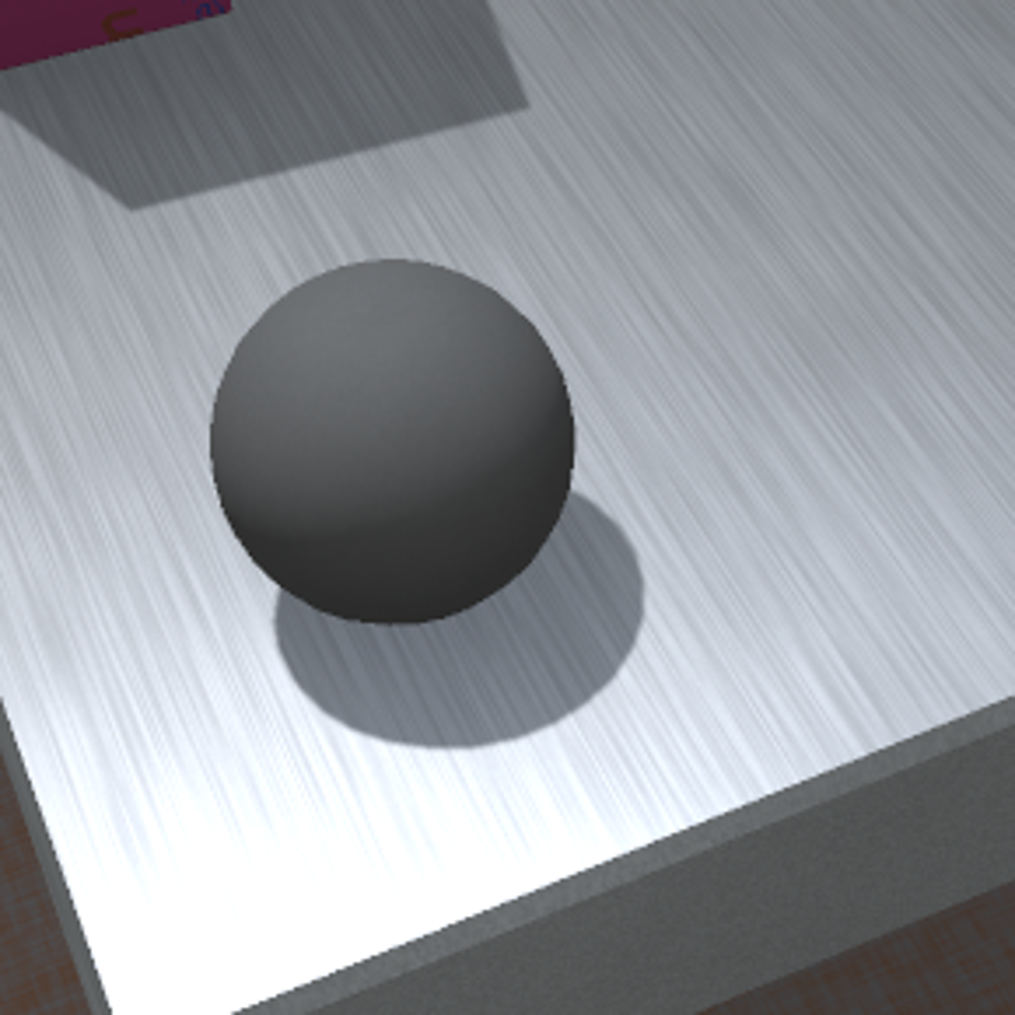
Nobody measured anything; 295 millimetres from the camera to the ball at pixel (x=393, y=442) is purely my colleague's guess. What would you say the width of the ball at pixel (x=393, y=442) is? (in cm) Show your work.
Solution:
Distance ~ 32.2 cm
Edges: (263, 571), (520, 313)
Span in pixels = sqrt((520 - 263)**2 + (571 - 313)**2) = 364 px
Focal length ~ 3030 px
Actual span = distance * span in pixels / focal length = 32.2 * 364 / 3030 = 3.9 cm
